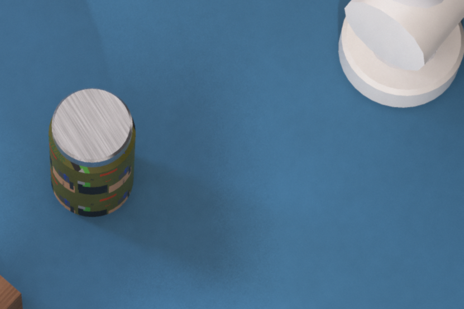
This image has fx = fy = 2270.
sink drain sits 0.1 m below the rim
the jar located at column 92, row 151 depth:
1.84 m
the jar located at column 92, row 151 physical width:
0.07 m
